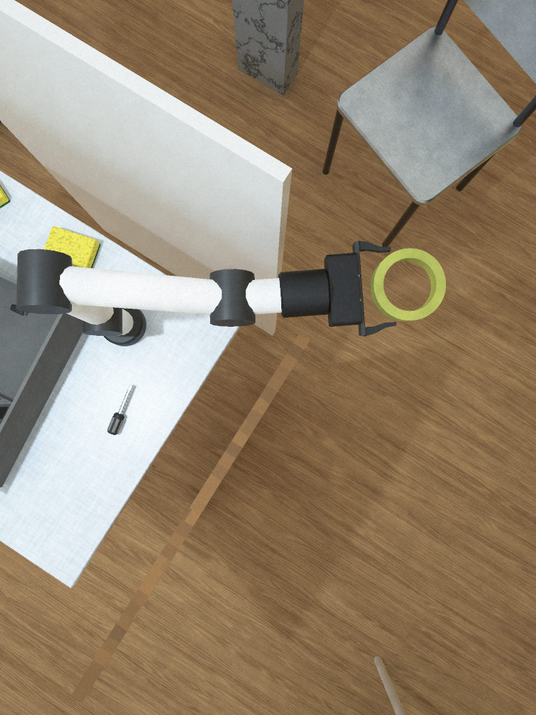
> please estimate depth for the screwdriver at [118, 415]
0.975 meters
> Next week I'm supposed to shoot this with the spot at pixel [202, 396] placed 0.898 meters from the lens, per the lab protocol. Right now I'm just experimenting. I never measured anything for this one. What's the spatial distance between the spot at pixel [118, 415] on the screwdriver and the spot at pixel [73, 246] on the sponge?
0.352 meters
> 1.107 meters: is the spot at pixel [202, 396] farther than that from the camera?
yes
